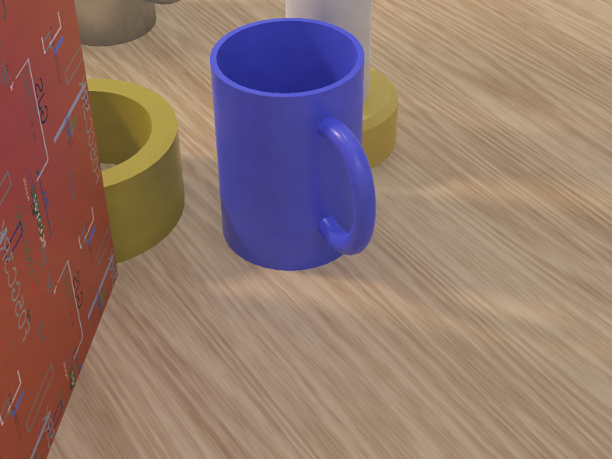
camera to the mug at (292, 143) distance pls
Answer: It's 46.5 centimeters away.
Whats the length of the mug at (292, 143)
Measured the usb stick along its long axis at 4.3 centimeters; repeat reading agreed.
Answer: Somewhere around 12.2 centimeters.
